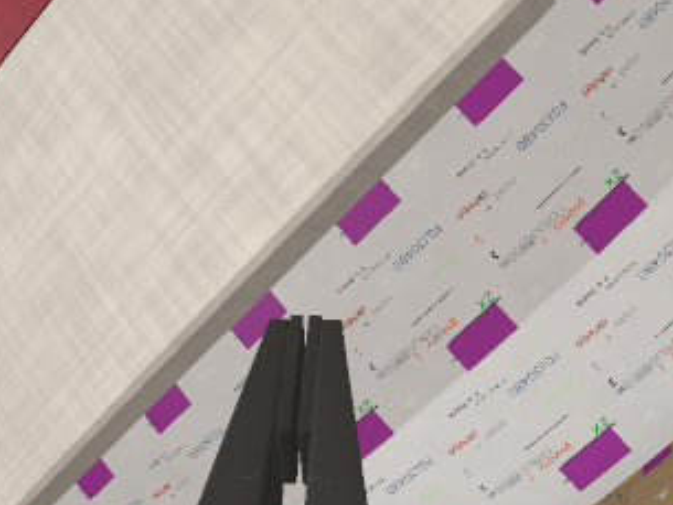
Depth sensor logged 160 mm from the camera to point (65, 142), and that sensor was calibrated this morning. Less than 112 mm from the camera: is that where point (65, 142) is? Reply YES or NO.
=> NO.
